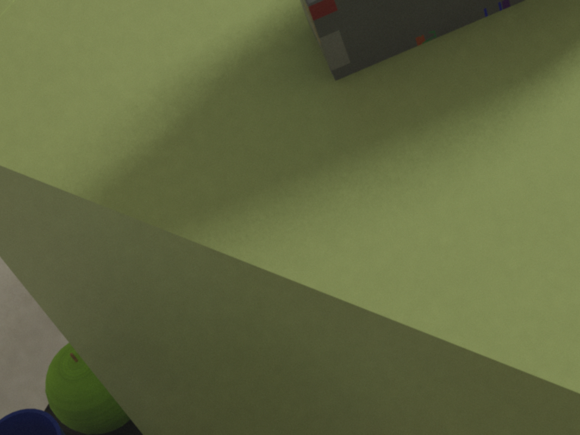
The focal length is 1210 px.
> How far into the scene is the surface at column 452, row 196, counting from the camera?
472 mm
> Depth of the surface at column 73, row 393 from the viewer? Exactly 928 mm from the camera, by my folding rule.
928 mm
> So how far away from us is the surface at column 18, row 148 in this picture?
561 mm
